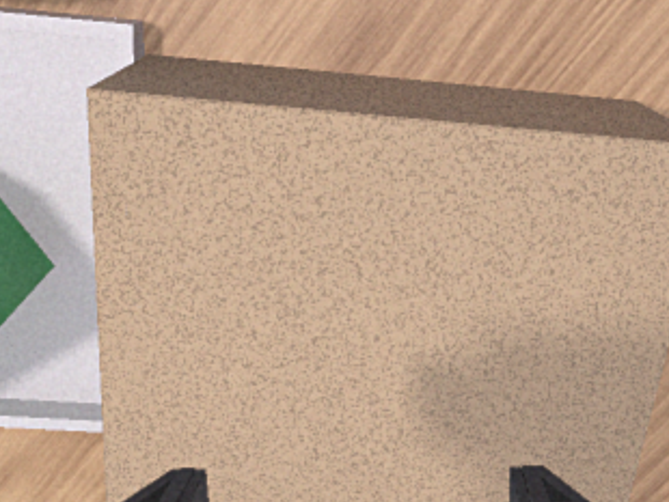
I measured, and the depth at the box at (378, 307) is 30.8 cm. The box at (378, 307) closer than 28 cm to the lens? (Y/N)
N
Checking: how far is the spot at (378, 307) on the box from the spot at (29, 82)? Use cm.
~18.6 cm
